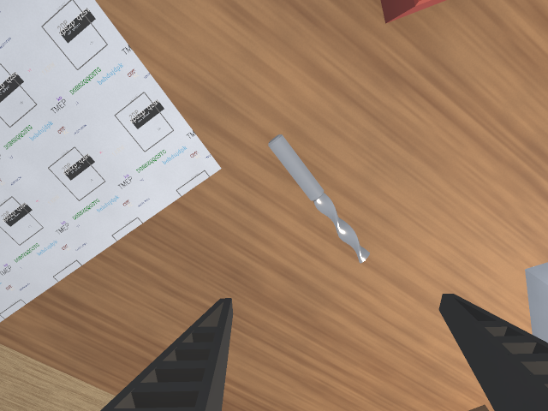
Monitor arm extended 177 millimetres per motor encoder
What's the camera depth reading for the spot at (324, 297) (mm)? About 235 millimetres
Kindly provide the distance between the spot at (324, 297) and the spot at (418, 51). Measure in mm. About 170 millimetres
